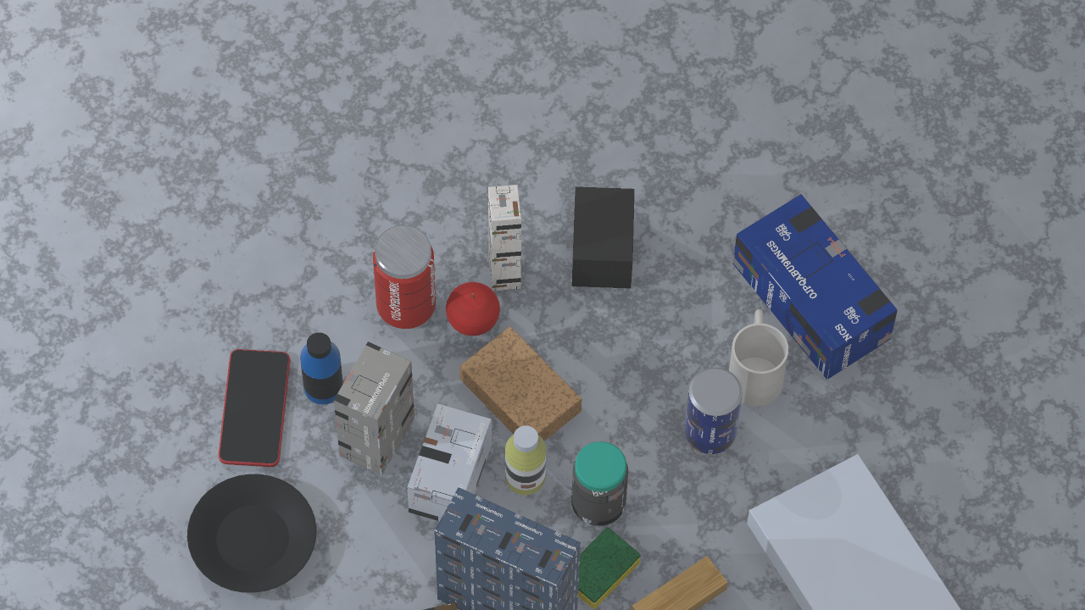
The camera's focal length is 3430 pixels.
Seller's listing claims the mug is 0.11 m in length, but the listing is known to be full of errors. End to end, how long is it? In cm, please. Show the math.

Depth ~ 431.5 cm
Edge pixels: (750, 405), (764, 323)
Size in the image = sqrt((764 - 750)**2 + (405 - 323)**2) = 83 px
Physical size = depth * size in the image / focal length = 431.5 * 83 / 3430 = 10.4 cm
